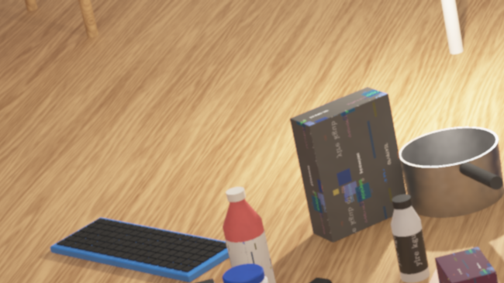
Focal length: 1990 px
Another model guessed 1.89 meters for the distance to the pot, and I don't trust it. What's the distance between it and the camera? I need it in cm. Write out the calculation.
Actual size: about 16.4 cm
Edges: (404, 180), (501, 164)
Apparent size = sqrt((501 - 404)^2 + (180 - 164)^2) = 98 px
Depth = focal length * actual size / apparent size = 1990 * 16.4 / 98 = 333.0 cm
